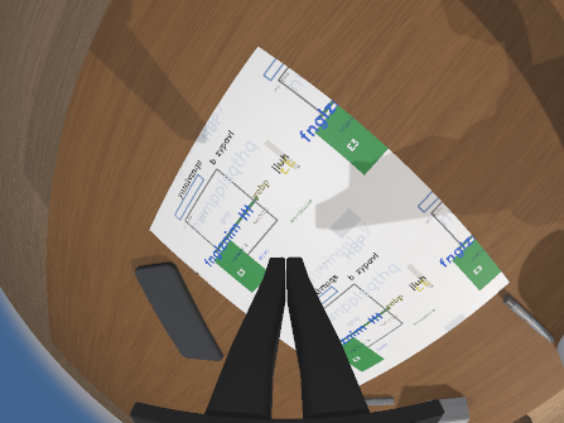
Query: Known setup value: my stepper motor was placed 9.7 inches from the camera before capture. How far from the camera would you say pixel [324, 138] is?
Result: Somewhere near 7.8 inches.
